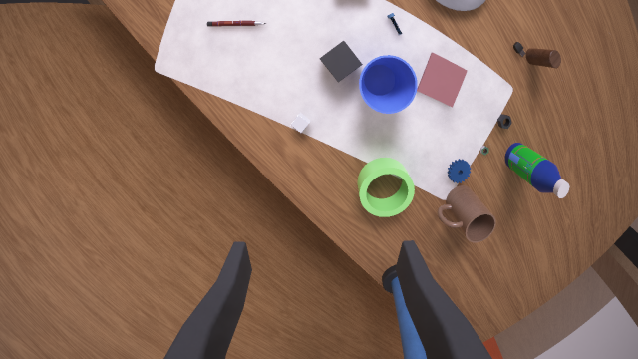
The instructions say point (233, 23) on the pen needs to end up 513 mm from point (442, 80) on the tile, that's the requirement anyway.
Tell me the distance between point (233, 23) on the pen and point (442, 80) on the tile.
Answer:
I get 369 mm.
